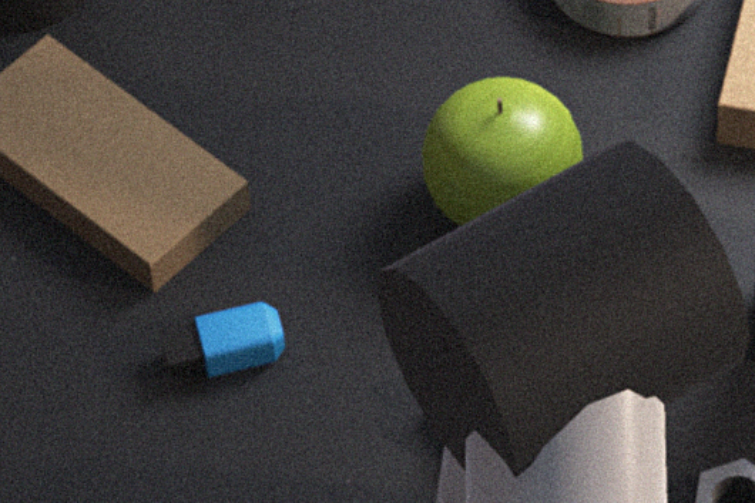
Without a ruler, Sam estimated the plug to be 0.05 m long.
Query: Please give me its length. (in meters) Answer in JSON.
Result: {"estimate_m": 0.06}
